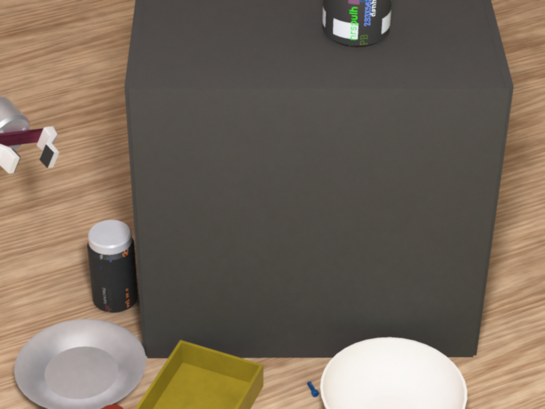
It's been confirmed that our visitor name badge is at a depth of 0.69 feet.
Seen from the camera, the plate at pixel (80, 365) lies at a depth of 5.7 feet.
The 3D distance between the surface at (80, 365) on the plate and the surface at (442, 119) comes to 1.8 feet.
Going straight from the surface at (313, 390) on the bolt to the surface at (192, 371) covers 0.5 feet.
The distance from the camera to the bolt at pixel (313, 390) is 5.6 feet.
